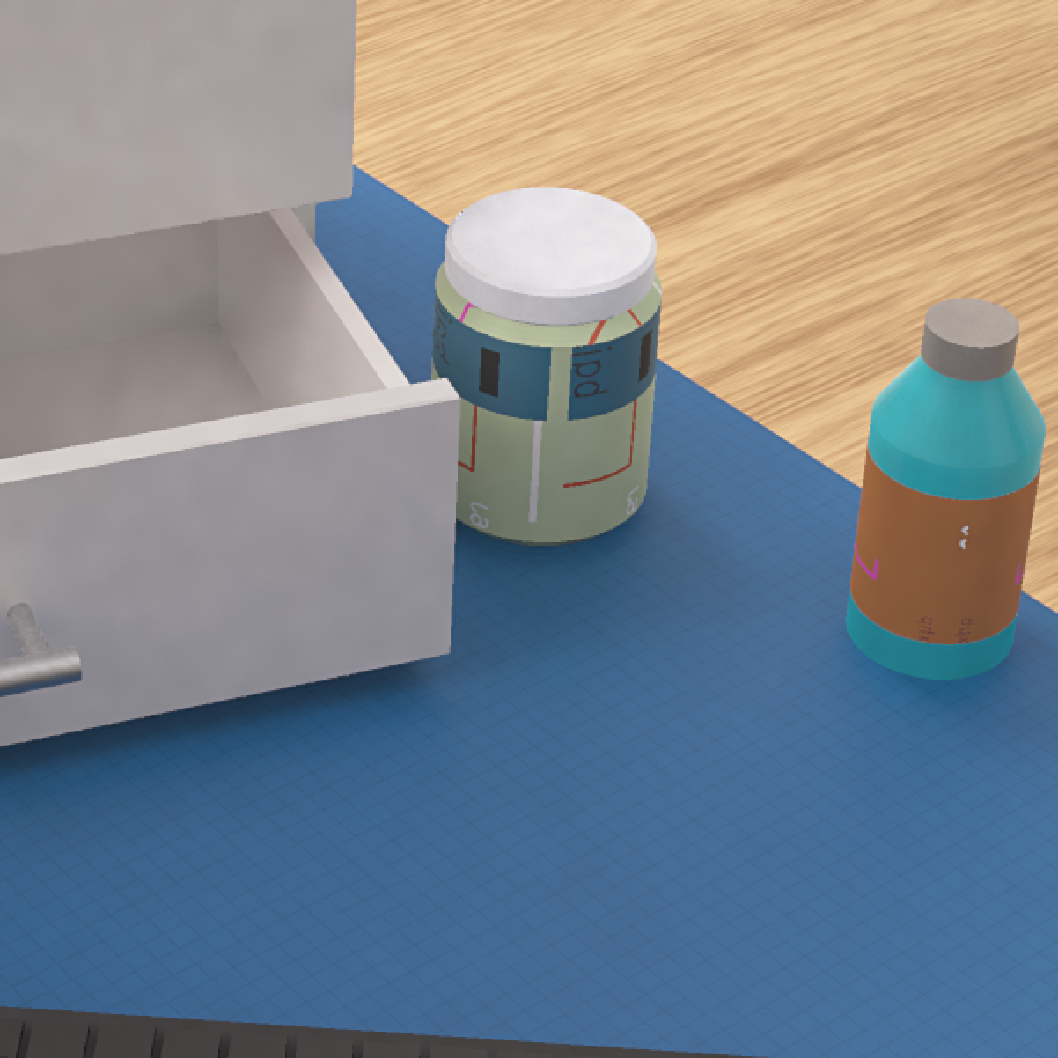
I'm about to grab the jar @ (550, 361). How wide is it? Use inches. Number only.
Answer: 3
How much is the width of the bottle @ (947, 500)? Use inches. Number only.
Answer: 2.2
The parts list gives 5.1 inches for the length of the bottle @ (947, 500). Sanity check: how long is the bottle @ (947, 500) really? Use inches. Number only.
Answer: 5.1
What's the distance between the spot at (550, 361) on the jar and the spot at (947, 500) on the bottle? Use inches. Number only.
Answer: 5.6
